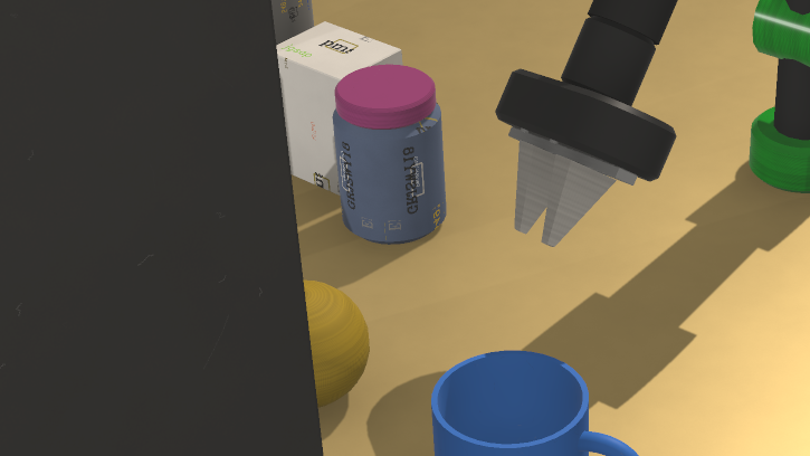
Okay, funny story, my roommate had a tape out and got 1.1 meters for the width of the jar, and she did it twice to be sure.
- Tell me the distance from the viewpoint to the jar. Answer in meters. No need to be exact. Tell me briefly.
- That's 1.05 meters.
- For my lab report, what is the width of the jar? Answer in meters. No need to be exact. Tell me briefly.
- It looks closer to 0.07 meters, so I'd double-check that 1.1 meters.
